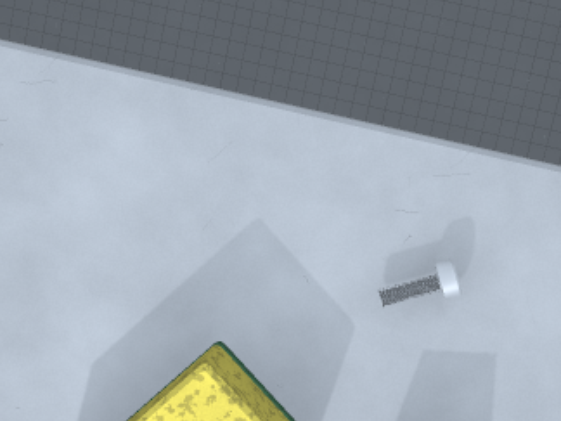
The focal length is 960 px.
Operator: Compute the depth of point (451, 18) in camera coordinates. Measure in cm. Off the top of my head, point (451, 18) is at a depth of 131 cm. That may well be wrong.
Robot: 110.2
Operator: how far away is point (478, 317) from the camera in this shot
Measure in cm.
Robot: 38.9
